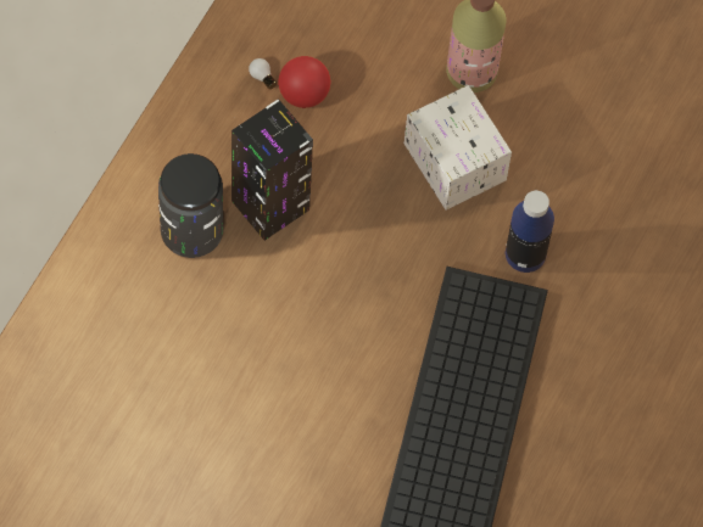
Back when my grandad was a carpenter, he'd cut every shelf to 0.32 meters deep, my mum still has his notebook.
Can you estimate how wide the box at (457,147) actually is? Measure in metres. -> 0.11
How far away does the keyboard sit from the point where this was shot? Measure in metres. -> 3.64
